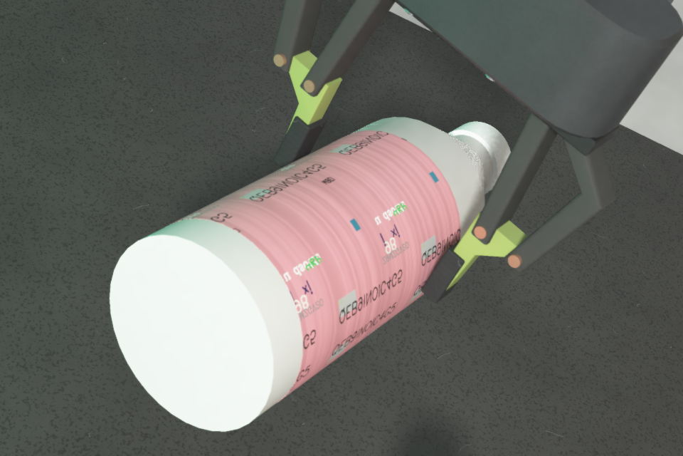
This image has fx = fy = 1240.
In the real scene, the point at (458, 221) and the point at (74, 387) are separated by 18.7 cm, point to point.
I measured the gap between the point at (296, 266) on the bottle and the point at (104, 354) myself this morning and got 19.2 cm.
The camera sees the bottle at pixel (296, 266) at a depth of 38.1 cm.
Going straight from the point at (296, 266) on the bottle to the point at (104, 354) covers 19.2 cm.
